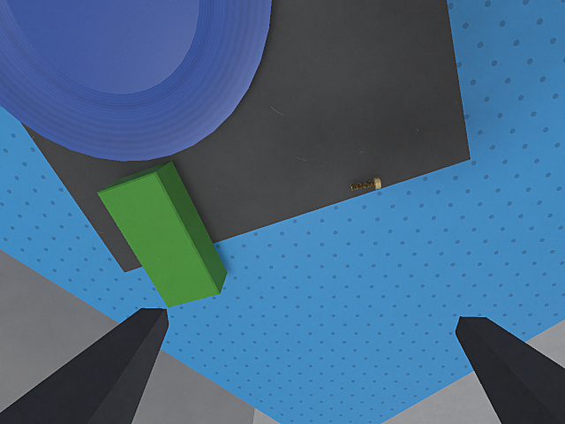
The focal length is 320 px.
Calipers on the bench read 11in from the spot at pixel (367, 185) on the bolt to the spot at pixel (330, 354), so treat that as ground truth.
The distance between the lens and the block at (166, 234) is 13.8in.
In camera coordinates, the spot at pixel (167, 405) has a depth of 28.2in.
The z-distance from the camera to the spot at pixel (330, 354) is 19in.
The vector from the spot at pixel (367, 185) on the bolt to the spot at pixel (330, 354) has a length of 11in.
